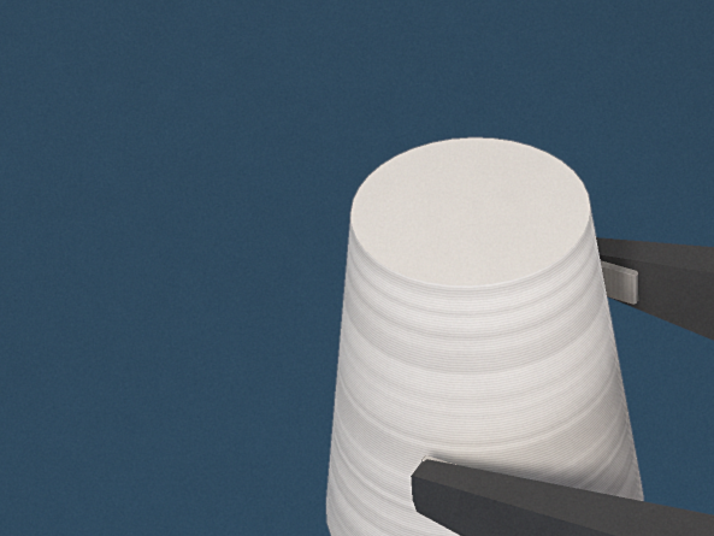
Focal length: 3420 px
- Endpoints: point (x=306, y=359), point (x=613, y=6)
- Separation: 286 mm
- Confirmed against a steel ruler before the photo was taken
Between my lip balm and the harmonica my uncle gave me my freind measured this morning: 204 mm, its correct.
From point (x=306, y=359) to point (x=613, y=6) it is 286 mm.
